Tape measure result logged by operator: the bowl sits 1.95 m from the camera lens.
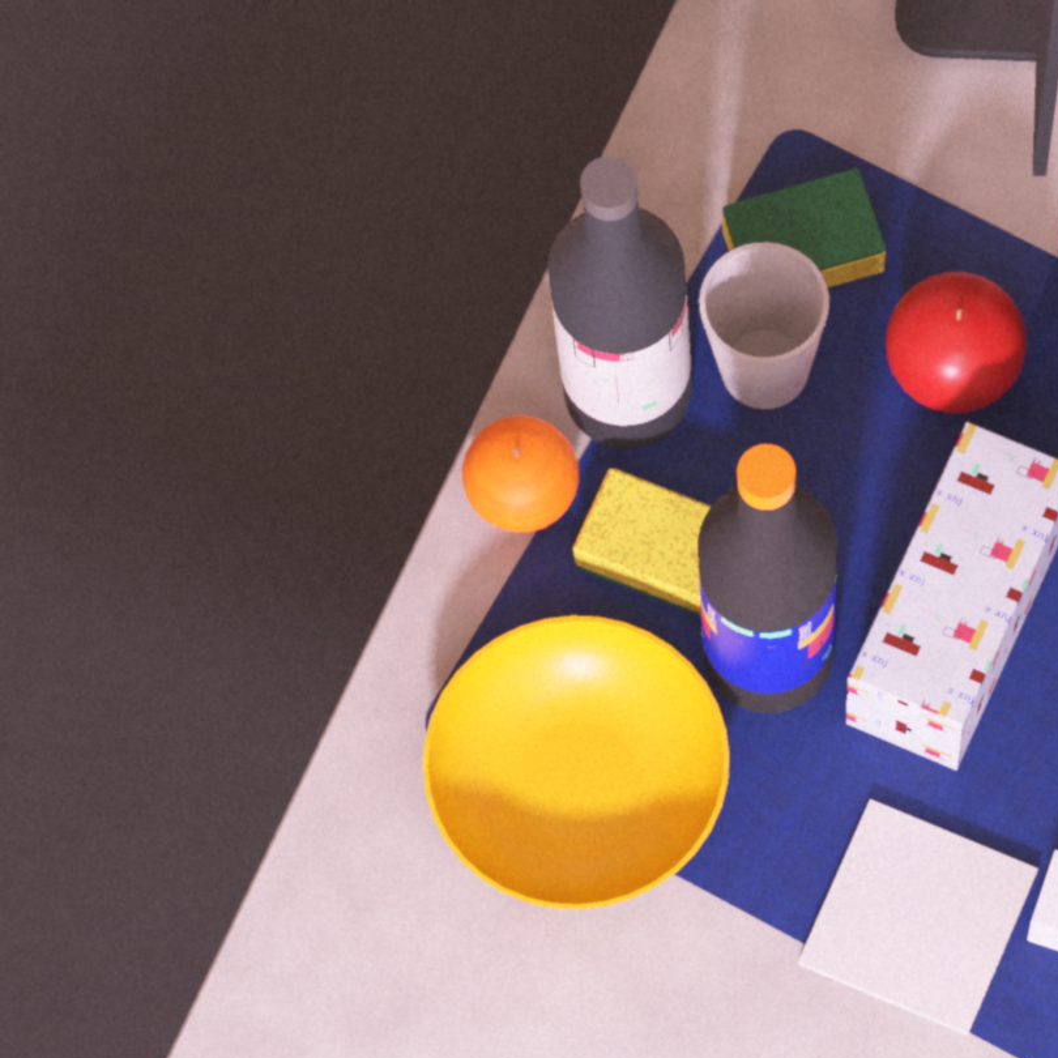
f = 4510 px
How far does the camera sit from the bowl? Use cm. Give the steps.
Distance ≈ 195.0 cm (given)
There's nothing to calculate: the depth is 195.0 cm.
